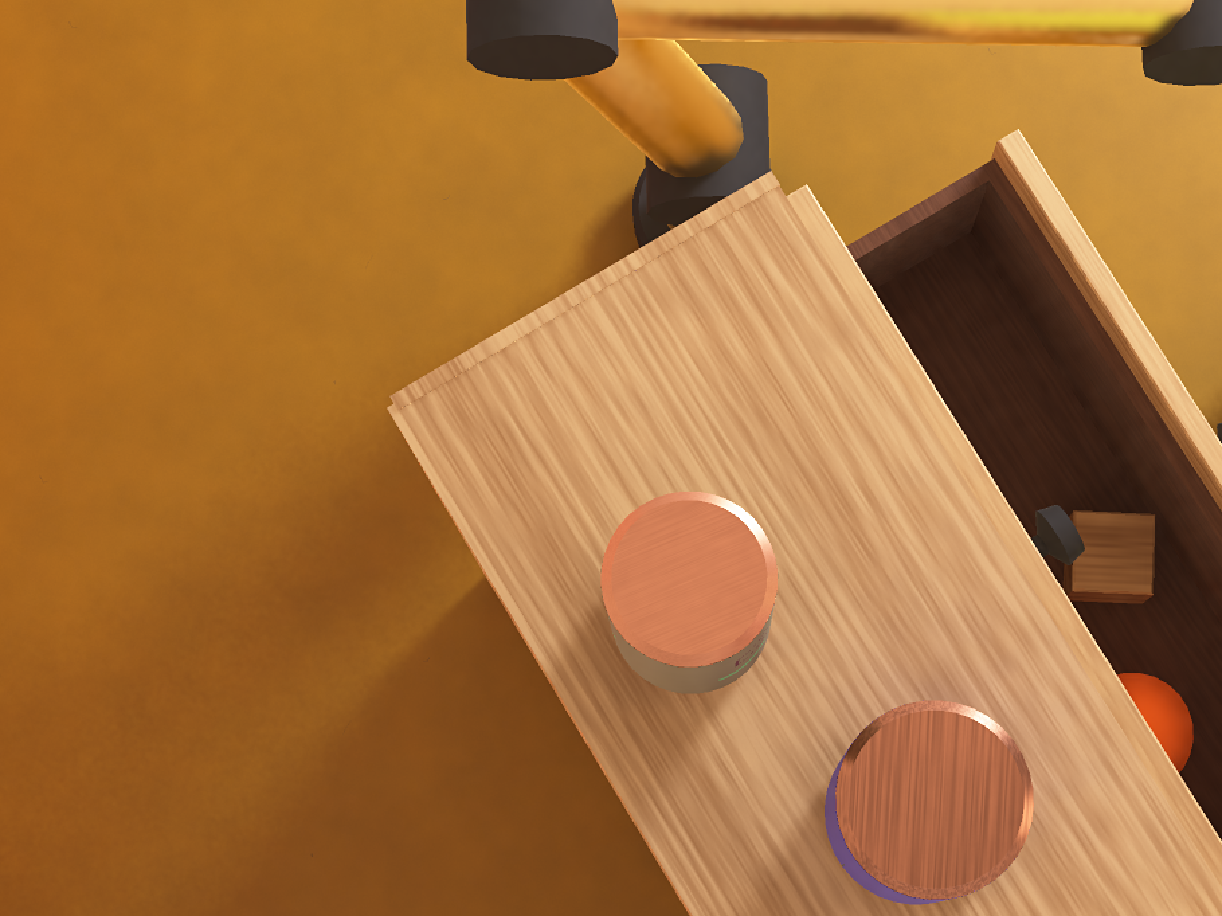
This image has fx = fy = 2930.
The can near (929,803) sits 1.09 m from the camera.
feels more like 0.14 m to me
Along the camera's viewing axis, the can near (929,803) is 1.09 m out.
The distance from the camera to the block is 1.45 m.
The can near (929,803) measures 0.08 m across.
